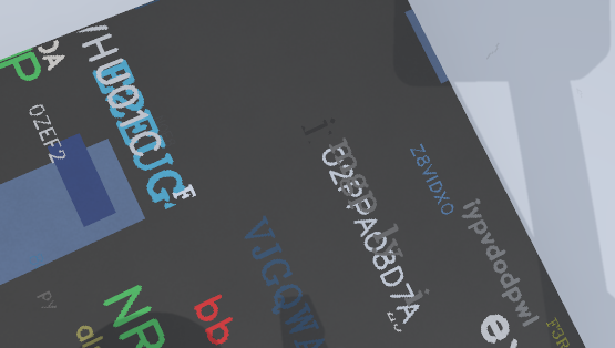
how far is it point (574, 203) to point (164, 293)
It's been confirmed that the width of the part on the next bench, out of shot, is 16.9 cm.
About 13 cm.
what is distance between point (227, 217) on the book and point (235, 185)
They're about 0.9 cm apart.
